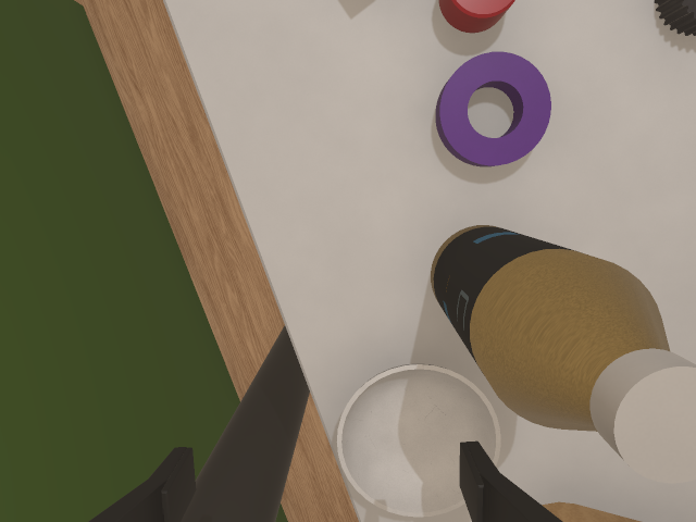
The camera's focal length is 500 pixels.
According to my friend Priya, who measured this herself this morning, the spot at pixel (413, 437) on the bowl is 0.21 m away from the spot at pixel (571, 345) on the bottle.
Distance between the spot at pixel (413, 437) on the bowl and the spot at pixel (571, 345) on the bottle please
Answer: 0.21 m
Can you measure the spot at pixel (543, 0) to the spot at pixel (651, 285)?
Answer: approximately 0.189 m
